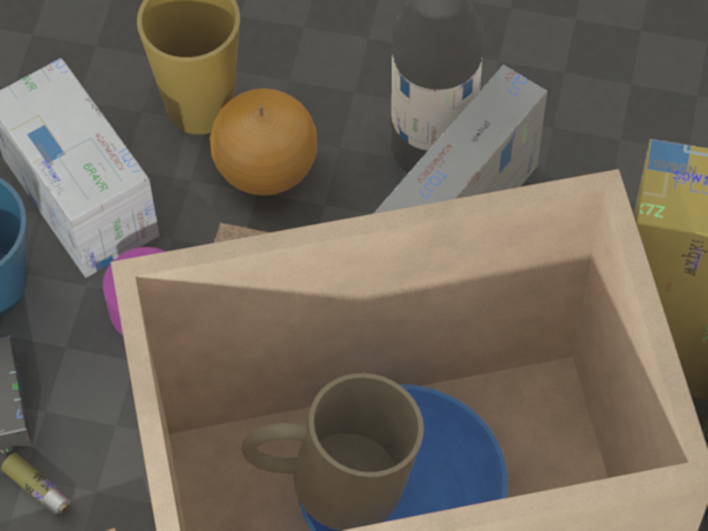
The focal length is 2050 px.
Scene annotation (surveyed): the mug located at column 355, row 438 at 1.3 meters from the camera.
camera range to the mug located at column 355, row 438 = 1.3 meters
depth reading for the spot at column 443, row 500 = 1.3 meters
